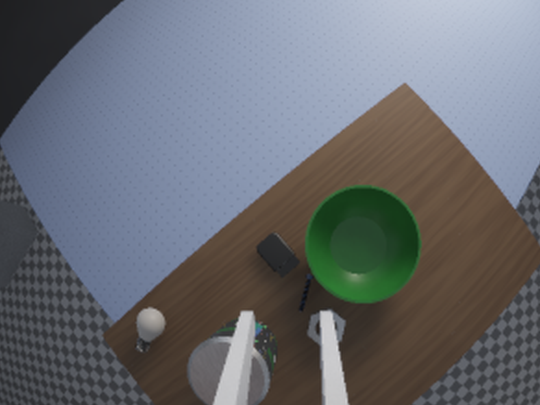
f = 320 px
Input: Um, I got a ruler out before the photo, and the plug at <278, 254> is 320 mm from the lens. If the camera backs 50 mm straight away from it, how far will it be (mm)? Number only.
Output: 370
